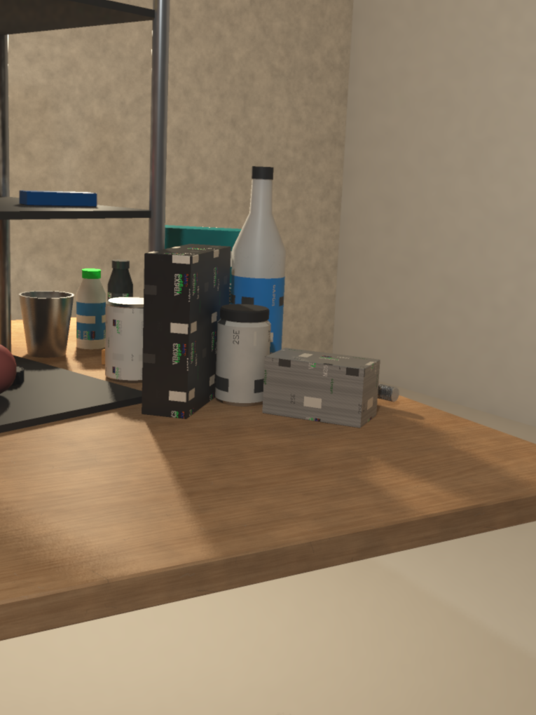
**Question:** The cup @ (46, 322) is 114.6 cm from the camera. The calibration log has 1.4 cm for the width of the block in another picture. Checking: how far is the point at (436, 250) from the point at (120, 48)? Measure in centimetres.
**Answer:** 147.5 cm.

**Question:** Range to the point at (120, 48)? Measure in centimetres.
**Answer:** 343.6 cm.

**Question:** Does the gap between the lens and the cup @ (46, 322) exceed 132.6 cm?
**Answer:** No.

